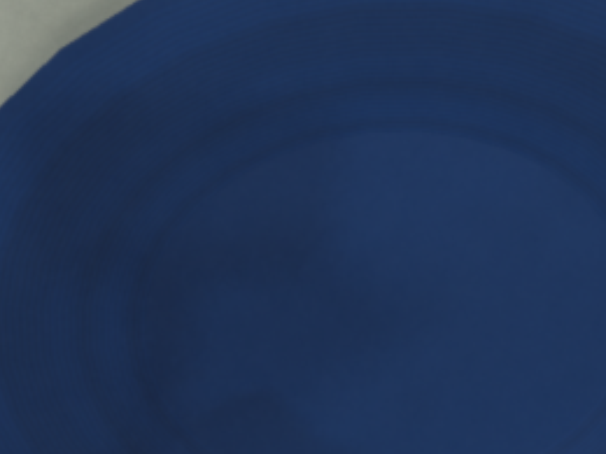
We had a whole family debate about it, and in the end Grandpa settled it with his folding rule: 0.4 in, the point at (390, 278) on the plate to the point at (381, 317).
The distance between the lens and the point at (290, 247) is 5.6 in.
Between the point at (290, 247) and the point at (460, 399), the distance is 2.1 in.
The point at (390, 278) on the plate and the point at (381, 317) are 0.4 in apart.
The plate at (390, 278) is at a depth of 5.7 in.
